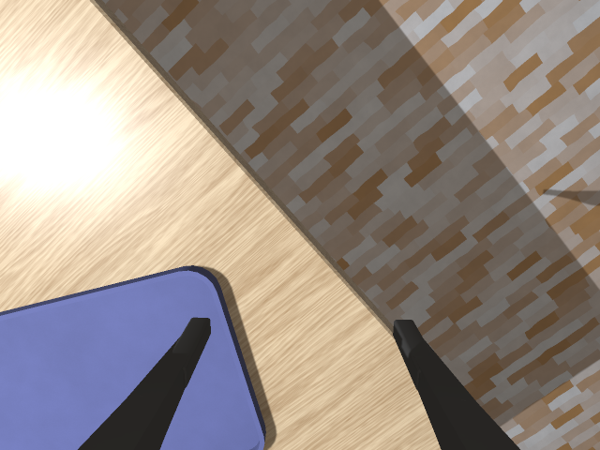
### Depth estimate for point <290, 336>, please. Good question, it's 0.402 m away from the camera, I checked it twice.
0.402 m.

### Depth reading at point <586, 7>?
1.189 m.

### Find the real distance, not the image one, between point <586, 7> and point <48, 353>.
1.604 m.

